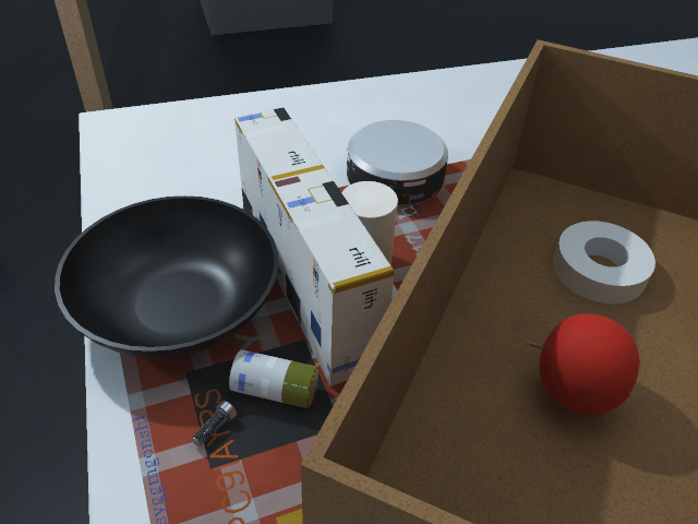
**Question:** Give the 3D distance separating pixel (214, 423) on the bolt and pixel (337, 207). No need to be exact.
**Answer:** They're about 15 centimeters apart.

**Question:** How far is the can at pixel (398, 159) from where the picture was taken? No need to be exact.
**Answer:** It's 54 centimeters away.

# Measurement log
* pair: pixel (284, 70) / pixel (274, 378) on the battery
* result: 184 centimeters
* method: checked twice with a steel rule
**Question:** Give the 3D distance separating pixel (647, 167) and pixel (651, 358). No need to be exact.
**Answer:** It comes to 18 centimeters.

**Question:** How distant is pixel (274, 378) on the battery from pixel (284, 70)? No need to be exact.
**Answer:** I get 184 centimeters.

